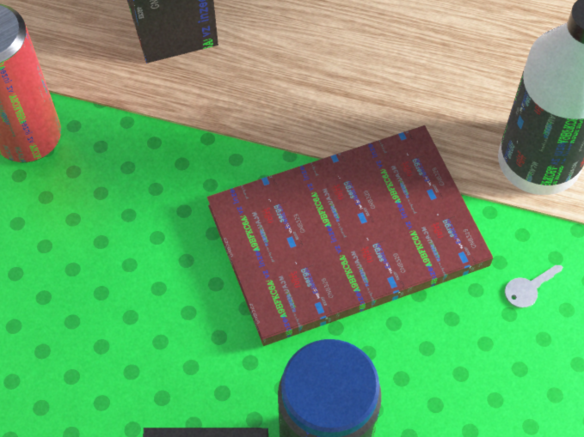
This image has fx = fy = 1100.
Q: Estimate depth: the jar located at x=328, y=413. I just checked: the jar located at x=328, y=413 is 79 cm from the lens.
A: 79 cm
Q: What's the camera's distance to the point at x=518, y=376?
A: 98.4 cm
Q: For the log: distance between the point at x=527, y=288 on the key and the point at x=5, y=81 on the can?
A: 51 cm
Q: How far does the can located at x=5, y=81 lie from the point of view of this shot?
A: 96.5 cm
